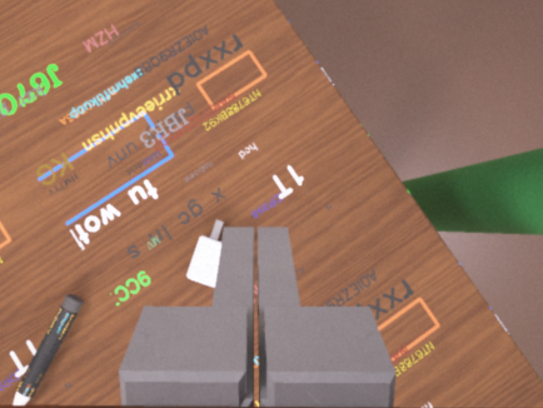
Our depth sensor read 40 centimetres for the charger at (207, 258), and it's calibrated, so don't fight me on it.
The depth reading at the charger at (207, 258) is 40 centimetres.
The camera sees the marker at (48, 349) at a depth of 39 centimetres.
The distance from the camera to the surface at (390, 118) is 135 centimetres.
